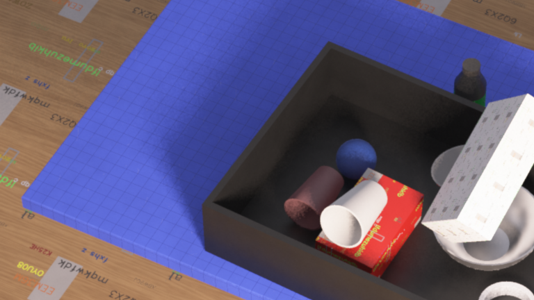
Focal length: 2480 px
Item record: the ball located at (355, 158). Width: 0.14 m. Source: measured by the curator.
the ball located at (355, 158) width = 0.14 m.
